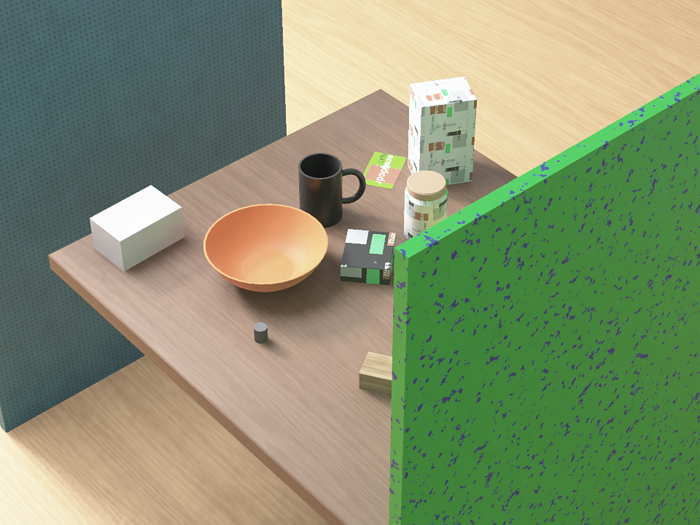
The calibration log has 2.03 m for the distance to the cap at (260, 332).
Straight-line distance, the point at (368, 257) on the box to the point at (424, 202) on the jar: 0.11 m.
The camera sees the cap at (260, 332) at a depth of 2.03 m.
